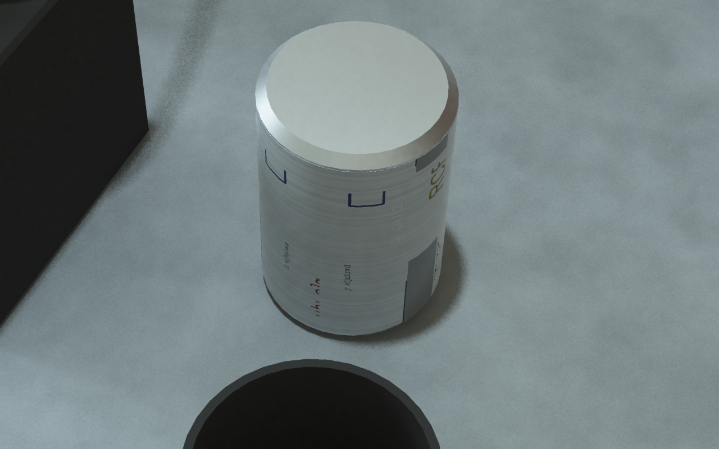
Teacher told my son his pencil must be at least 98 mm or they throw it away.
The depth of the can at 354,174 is 542 mm.
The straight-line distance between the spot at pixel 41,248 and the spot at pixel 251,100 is 127 mm.
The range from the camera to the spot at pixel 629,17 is 744 mm.
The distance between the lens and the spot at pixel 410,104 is 555 mm.
